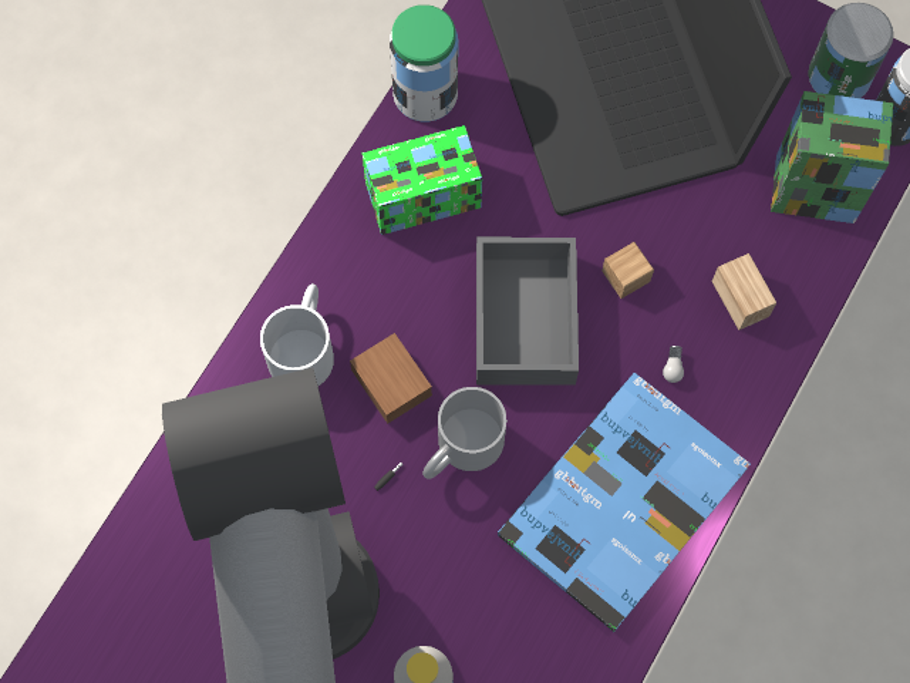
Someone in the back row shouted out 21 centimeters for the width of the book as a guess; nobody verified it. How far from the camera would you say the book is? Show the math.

Actual size ≈ 15.9 cm
Opposite edges: (566, 451), (682, 548)
Apparent size = √((682 - 566)² + (548 - 451)²) = 151 px
Focal length ≈ 1670 px
Depth = focal length × actual size / apparent size = 1670 × 15.9 / 151 = 175.8 cm
